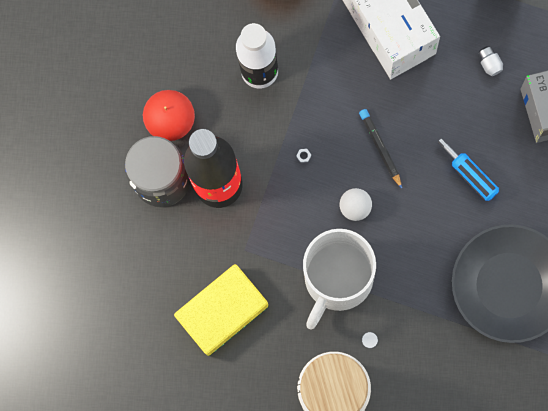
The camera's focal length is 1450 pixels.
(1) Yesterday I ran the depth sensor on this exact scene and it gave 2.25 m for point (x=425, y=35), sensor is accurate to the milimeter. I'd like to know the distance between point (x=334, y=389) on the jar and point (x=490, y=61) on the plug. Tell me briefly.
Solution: It comes to 0.6 m.
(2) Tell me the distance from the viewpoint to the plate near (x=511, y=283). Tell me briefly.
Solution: The camera is 2.27 m from the plate near (x=511, y=283).
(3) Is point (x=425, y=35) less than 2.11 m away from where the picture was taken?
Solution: Nope.
